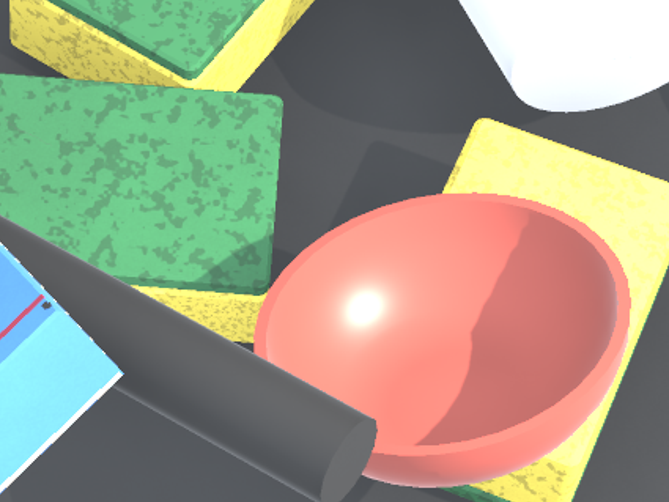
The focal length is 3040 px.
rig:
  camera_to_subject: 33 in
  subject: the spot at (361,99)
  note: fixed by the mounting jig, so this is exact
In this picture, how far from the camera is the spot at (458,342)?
That's 29.5 in.

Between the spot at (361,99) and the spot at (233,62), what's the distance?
It comes to 1.6 in.

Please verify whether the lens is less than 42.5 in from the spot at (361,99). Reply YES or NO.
YES.

